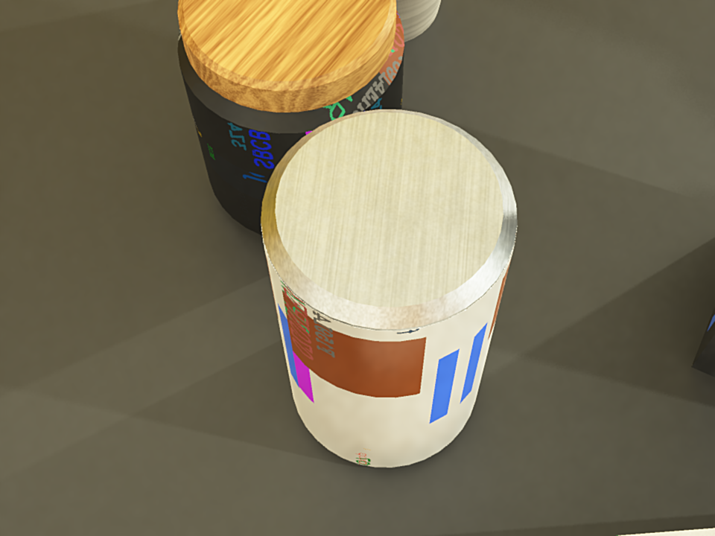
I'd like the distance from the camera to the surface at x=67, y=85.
432 millimetres

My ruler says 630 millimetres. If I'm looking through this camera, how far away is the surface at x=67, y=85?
630 millimetres

